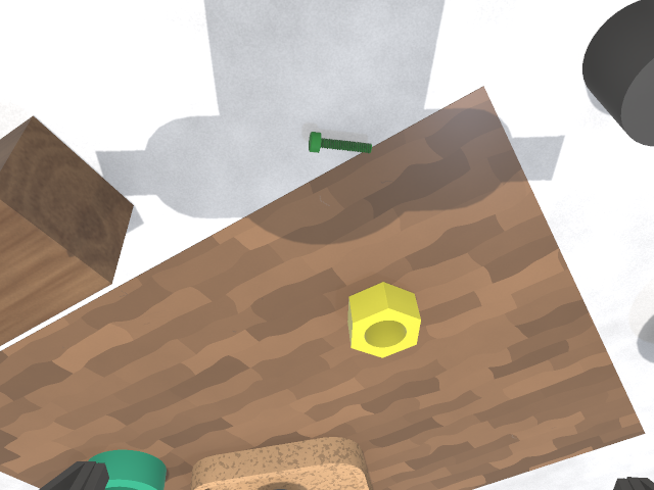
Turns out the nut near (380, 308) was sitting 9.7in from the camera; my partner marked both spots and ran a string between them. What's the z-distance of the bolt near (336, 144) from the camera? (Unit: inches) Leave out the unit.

7.9

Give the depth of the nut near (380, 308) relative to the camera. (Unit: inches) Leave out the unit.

9.7

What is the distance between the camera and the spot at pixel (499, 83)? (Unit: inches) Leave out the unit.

7.7

